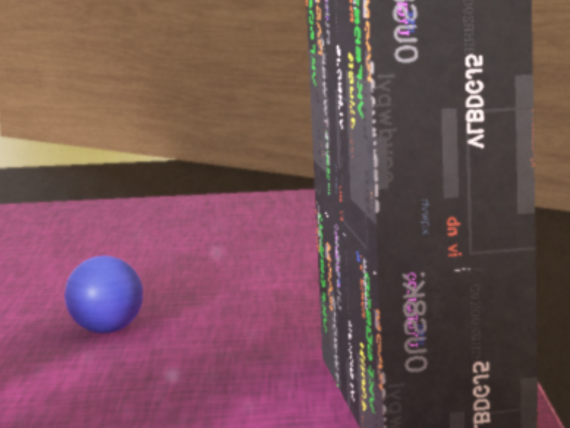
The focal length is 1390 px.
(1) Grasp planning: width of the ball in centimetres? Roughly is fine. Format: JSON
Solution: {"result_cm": 4}
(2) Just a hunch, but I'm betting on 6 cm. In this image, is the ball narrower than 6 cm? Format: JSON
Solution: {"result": true}
